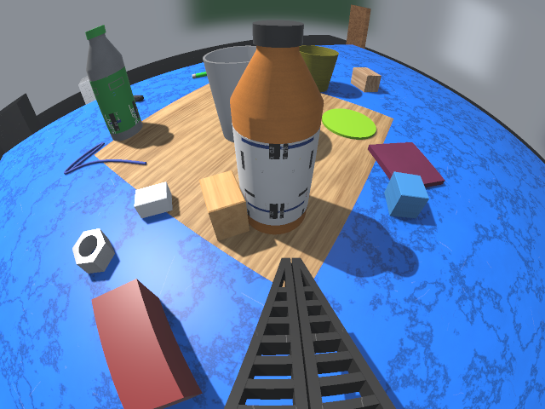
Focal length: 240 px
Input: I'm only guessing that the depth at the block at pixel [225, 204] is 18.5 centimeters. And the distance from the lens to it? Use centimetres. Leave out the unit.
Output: 18.8
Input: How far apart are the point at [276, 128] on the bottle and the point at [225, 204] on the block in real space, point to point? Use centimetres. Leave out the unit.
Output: 7.9
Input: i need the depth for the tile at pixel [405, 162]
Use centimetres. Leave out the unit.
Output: 28.4
